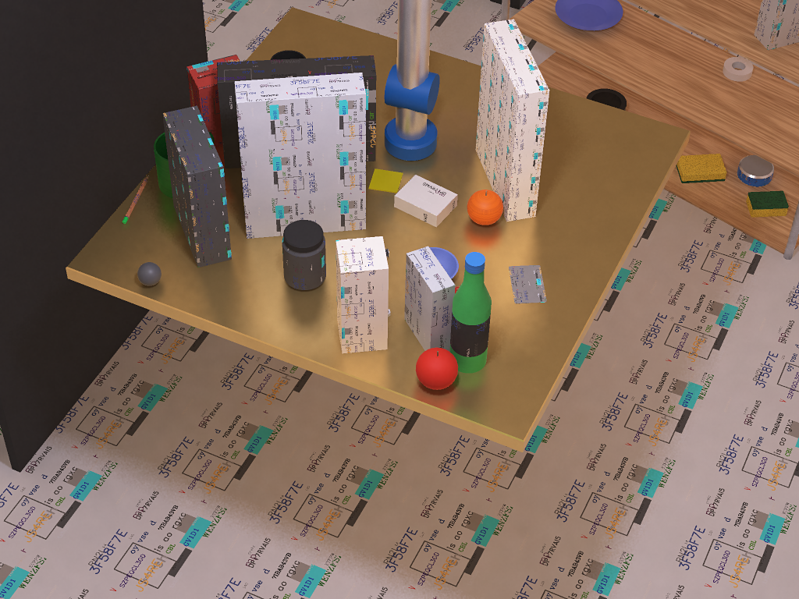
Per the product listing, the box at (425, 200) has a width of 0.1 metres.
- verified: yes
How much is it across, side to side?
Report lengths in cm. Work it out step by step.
True size ≈ 10.0 cm (given)
No estimate is needed, so the answer is 10.0 cm.
